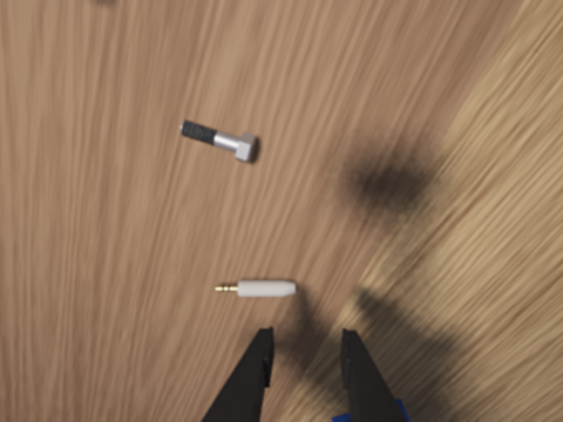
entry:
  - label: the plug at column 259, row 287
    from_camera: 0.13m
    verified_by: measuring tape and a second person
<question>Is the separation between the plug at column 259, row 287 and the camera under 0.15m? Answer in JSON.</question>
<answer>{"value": true}</answer>
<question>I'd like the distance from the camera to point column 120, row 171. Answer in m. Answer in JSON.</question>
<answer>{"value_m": 0.12}</answer>
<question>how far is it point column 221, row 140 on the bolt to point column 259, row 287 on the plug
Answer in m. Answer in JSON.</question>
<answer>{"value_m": 0.07}</answer>
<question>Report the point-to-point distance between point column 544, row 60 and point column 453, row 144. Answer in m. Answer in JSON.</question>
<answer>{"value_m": 0.04}</answer>
